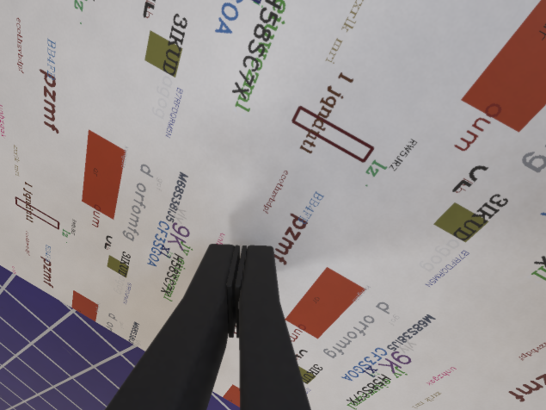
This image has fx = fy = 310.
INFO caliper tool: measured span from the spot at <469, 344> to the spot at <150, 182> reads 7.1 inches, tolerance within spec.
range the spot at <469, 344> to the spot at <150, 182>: 7.1 inches
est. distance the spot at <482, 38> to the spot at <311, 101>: 2.2 inches
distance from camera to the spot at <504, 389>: 6.2 inches
